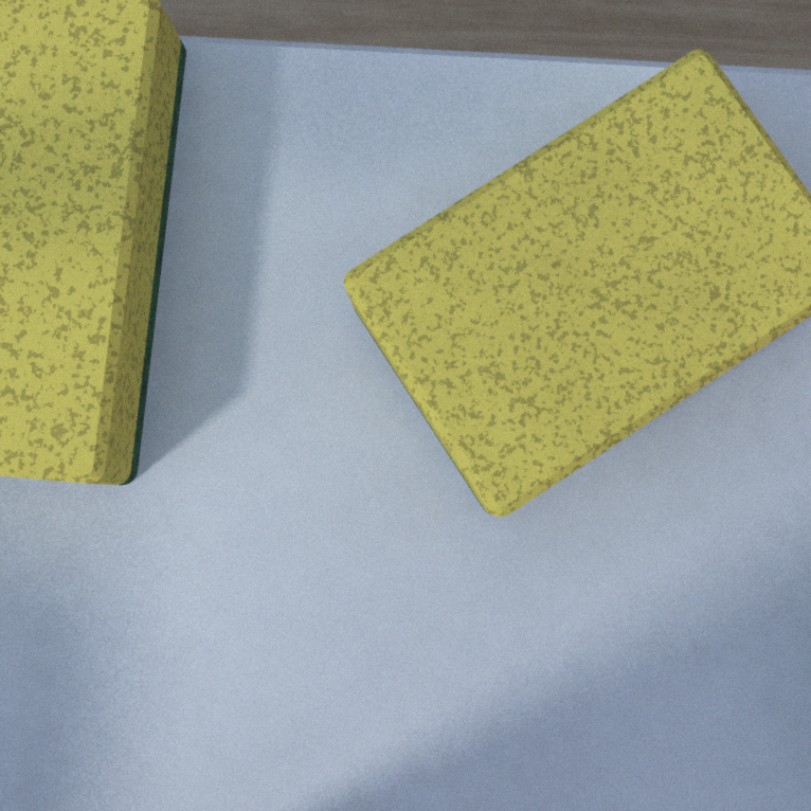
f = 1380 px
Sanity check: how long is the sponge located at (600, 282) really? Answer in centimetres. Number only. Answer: 9
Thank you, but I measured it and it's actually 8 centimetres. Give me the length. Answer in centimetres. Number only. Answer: 8
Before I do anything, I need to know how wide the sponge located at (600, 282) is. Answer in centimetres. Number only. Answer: 5
